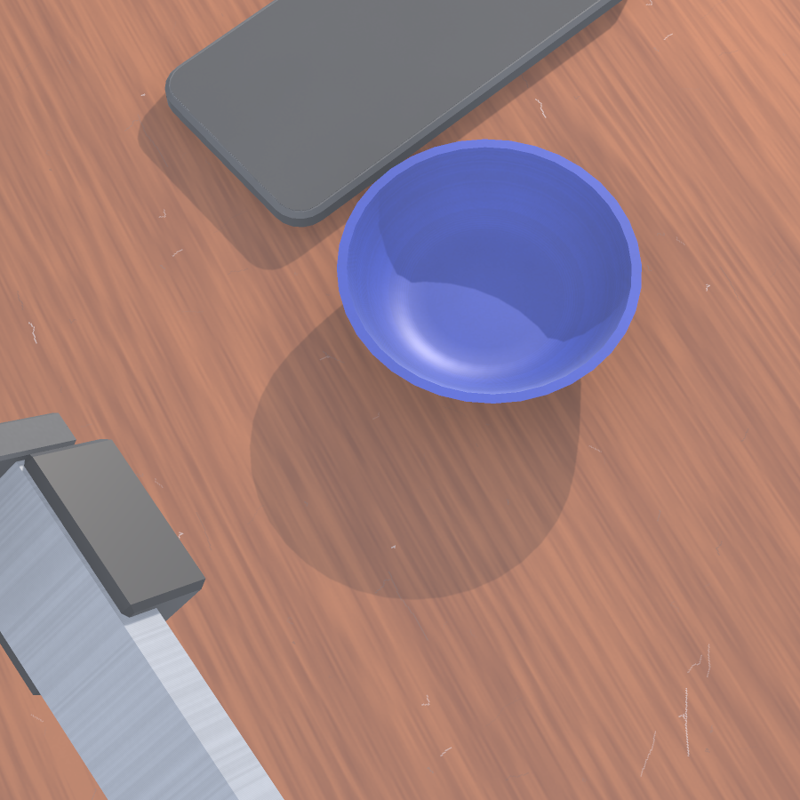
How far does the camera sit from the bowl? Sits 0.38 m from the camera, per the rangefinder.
0.38 m.
